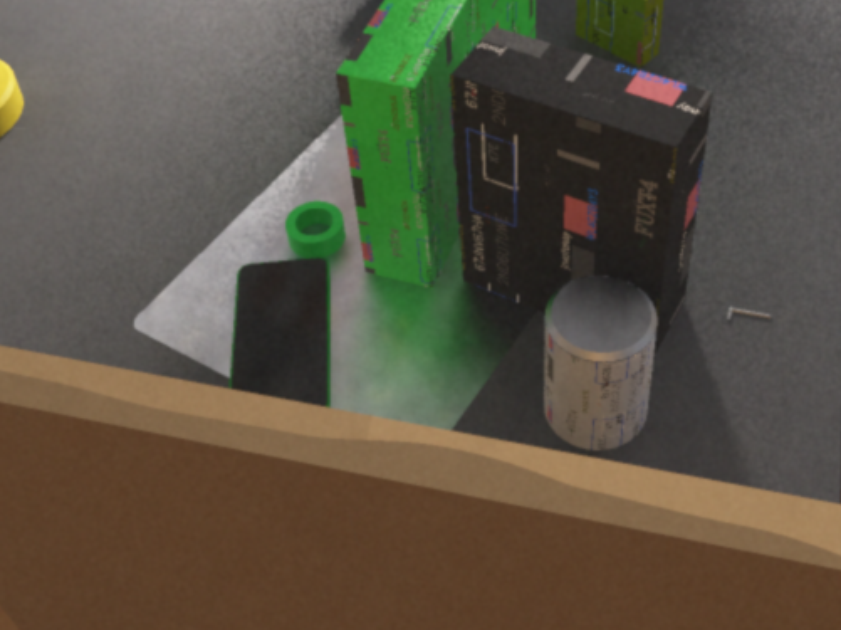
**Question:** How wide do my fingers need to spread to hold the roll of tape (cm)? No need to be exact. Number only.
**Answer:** 5

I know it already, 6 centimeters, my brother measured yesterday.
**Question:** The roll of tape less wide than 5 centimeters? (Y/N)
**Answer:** N.

